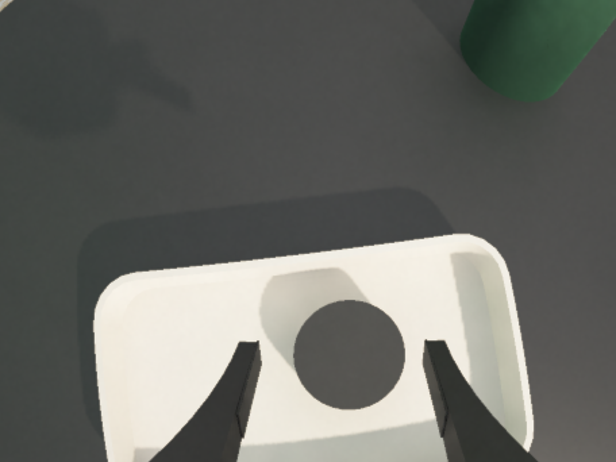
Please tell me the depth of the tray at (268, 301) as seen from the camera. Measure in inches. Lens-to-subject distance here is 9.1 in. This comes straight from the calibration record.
9.1 in
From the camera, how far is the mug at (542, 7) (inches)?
7.3 in
